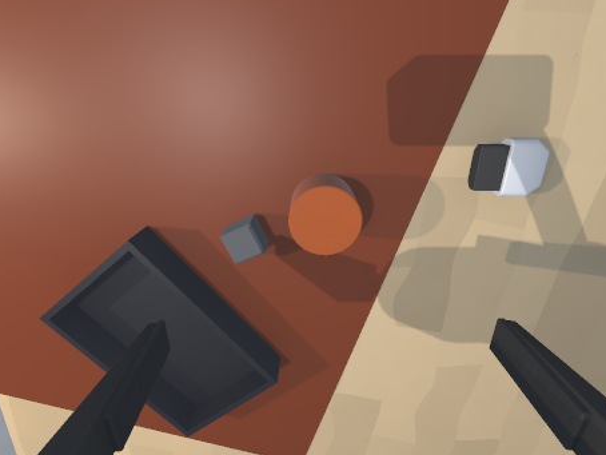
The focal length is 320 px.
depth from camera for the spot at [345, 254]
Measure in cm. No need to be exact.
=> About 19 cm
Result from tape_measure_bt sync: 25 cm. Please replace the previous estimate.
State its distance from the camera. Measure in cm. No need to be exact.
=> 25 cm
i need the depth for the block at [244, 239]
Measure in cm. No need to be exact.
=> About 22 cm
